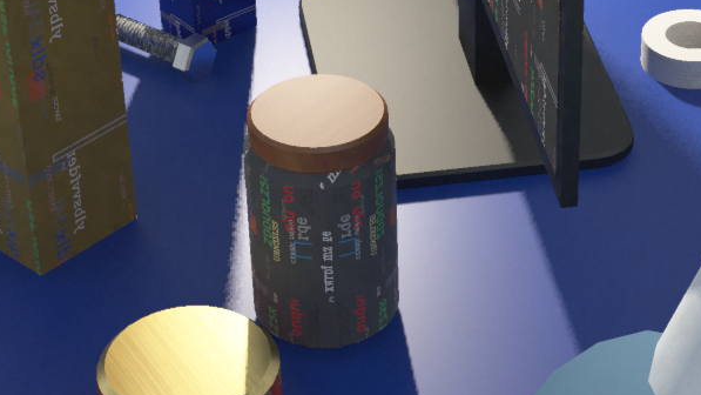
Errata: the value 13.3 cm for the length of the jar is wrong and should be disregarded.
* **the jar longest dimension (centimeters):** 13.4
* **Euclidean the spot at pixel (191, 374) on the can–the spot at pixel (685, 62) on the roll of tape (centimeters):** 39.1
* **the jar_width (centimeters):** 7.1
